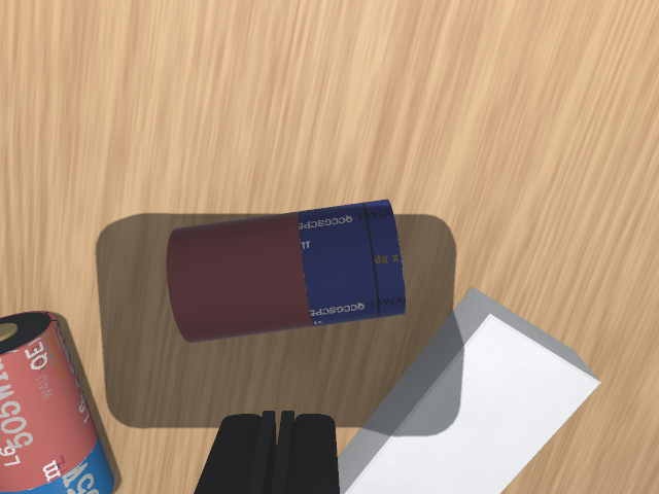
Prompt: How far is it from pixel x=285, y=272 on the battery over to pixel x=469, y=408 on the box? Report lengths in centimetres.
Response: Roughly 7.4 centimeters

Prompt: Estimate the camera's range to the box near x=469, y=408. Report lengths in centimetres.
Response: Roughly 18.1 centimeters

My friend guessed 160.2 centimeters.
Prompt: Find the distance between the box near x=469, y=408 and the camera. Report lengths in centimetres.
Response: Roughly 18.1 centimeters

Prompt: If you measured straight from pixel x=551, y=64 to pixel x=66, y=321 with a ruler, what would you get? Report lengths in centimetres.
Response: Roughly 16.7 centimeters

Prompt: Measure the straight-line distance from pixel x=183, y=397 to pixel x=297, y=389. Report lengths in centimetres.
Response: Roughly 3.8 centimeters

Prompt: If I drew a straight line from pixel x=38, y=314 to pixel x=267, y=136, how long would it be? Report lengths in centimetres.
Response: Roughly 9 centimeters

